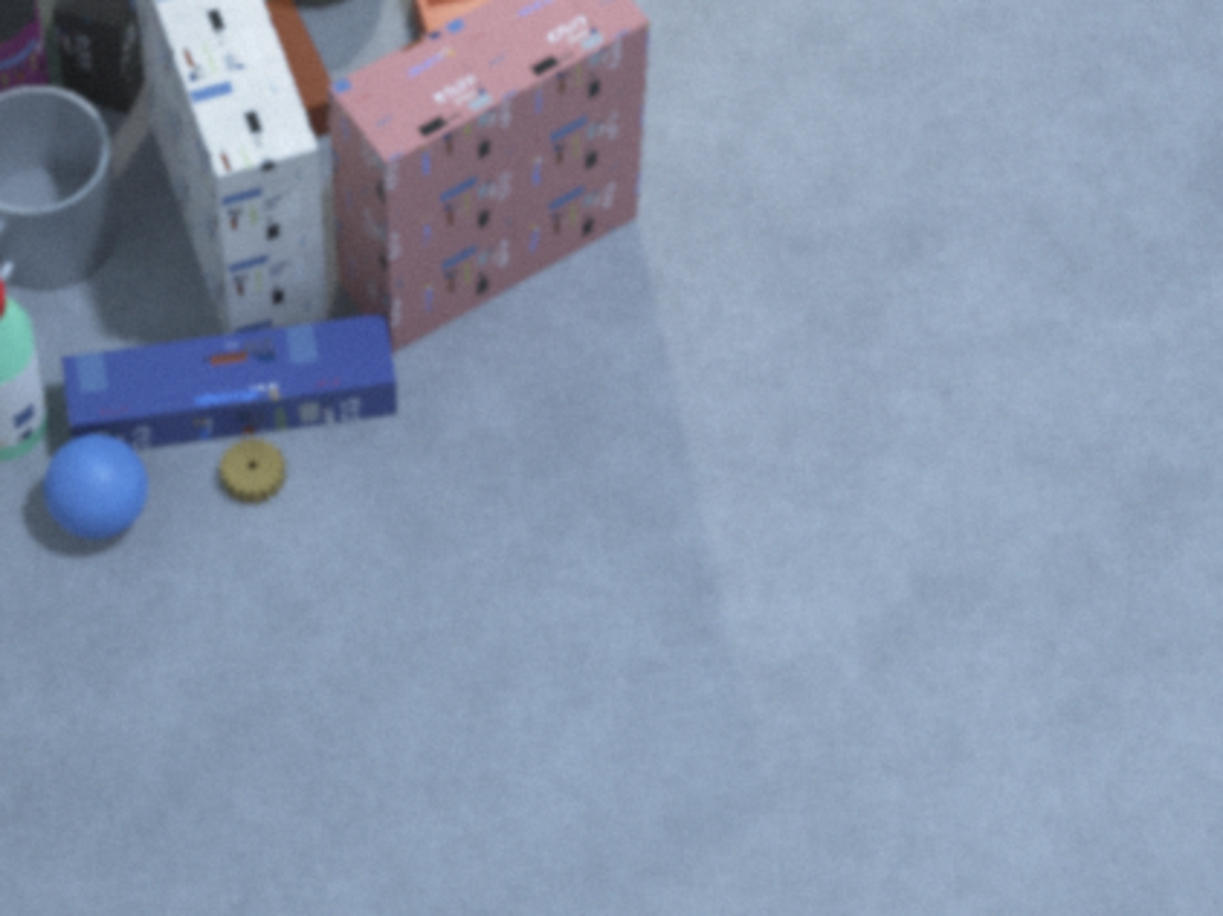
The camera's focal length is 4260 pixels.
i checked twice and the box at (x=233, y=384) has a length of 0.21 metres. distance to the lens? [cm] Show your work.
Real size ≈ 21.0 cm (from the question)
Edge pixels: (67, 407), (391, 364)
Apparent size = sqrt((391 - 67)^2 + (407 - 364)^2) = 327 px
Distance = focal length * real size / apparent size = 4260 * 21.0 / 327 = 273.6 cm
